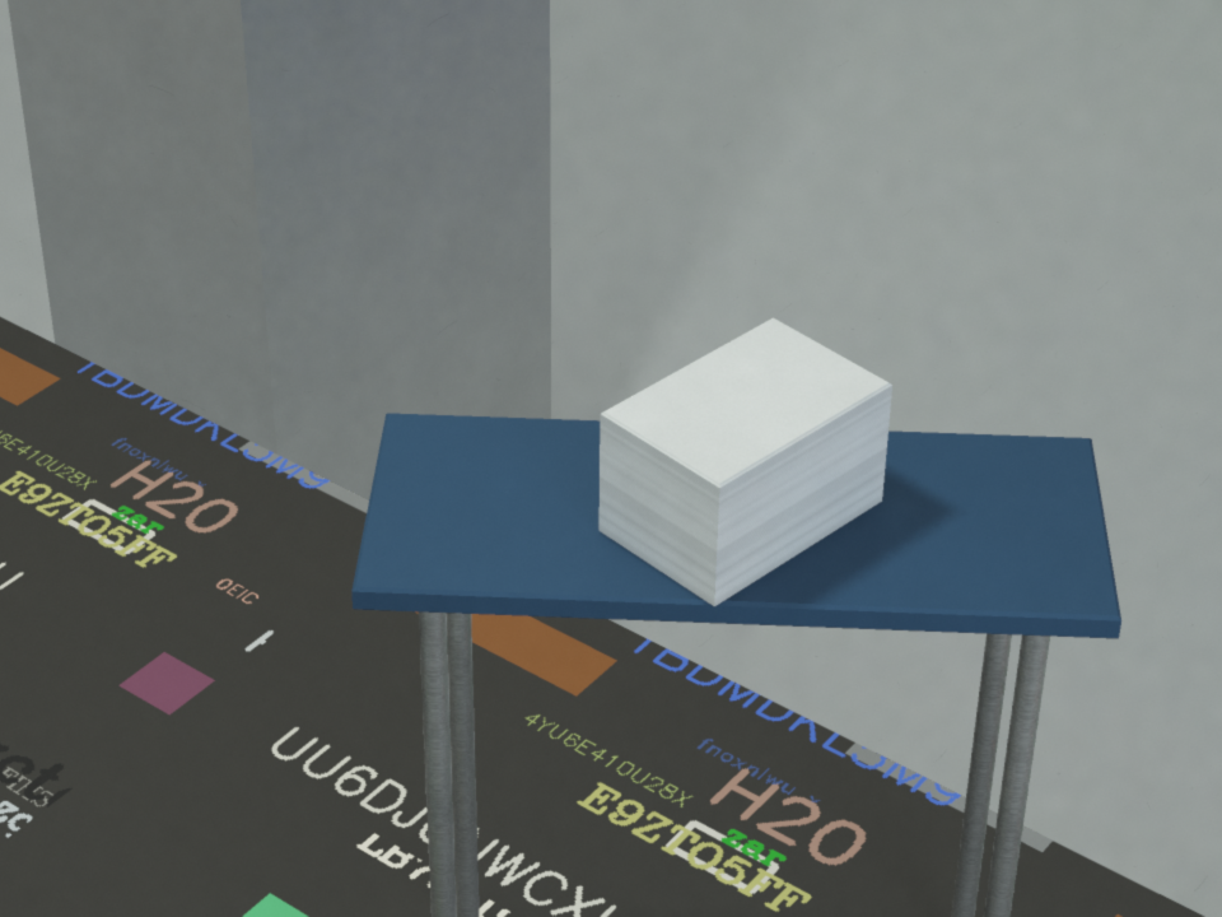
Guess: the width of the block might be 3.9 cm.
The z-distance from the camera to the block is 68.7 cm.
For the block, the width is 5.8 cm.
